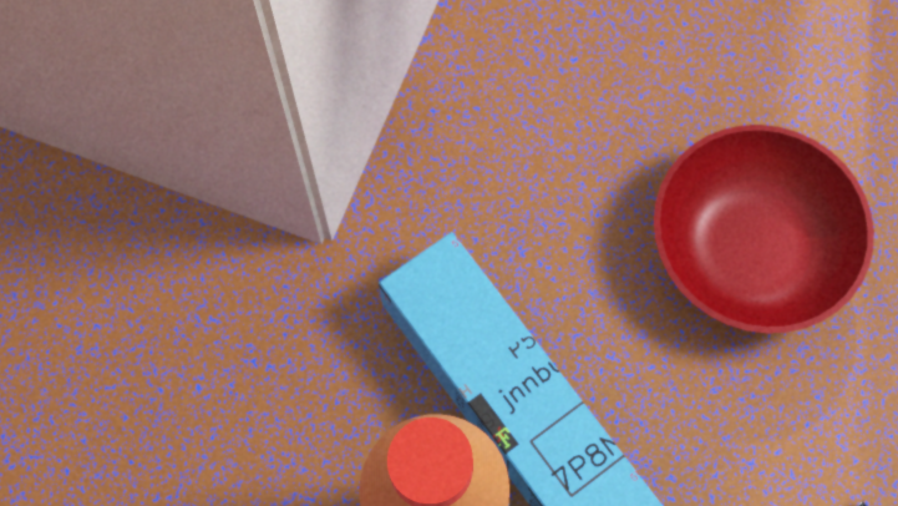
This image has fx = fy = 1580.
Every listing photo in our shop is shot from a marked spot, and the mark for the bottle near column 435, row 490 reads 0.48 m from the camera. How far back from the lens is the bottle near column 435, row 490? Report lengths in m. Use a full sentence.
Seen from the camera, the bottle near column 435, row 490 lies at a depth of 0.48 m.
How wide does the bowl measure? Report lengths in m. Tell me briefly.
Measured across, the bowl comes to 0.09 m.
